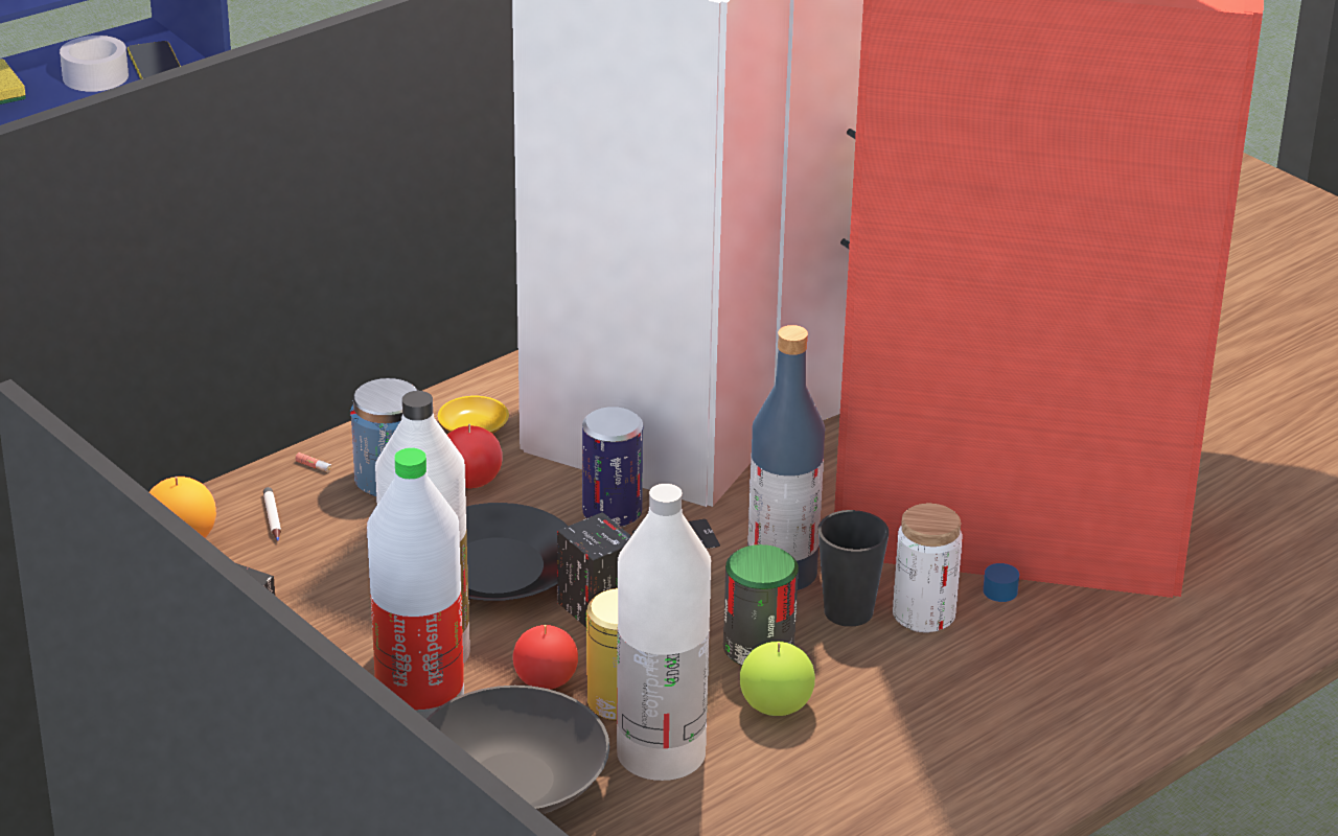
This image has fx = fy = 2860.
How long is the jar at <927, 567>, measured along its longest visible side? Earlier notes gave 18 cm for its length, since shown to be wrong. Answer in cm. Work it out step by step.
Depth ≈ 297.6 cm
Edge pixels: (922, 632), (932, 503)
Span in the image = √((932 − 922)² + (632 − 503)²) = 129 px
True span = depth × span in the image / focal length = 297.6 × 129 / 2860 = 13.4 cm
